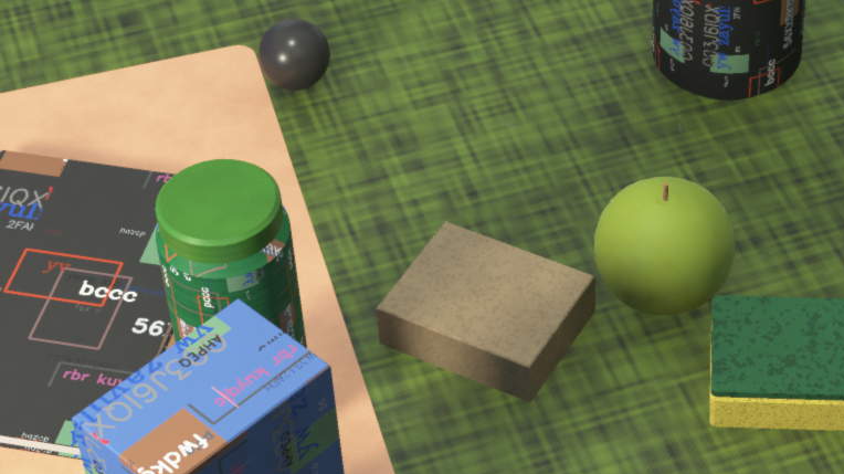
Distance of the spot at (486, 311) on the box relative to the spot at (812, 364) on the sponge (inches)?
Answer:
6.4 inches
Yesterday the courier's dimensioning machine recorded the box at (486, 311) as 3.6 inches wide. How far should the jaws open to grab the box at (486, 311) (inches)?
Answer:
3.6 inches
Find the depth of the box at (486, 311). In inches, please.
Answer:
46.6 inches
